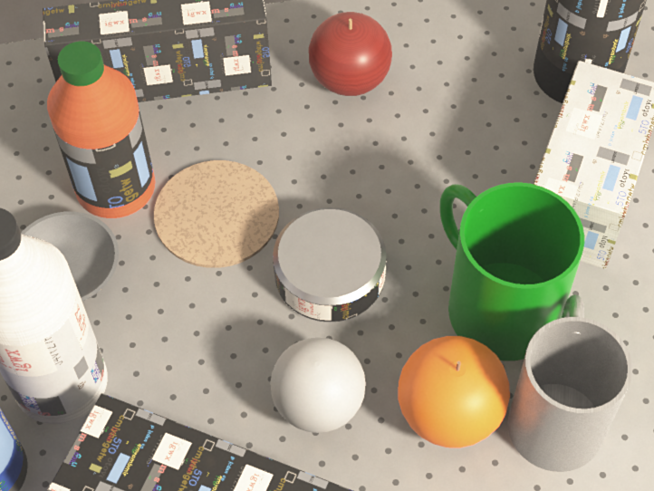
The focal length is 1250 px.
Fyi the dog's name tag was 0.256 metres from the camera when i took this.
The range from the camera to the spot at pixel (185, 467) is 0.807 metres.
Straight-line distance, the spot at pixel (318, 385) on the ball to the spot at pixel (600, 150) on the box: 0.277 metres.
